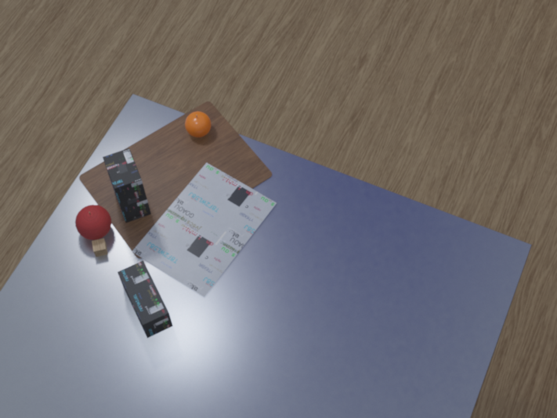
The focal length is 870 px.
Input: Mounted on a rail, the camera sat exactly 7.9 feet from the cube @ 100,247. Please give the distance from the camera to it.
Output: Depth: 7.9 feet.
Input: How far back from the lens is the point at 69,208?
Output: 8.2 feet.
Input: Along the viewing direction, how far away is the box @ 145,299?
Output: It's 7.4 feet away.
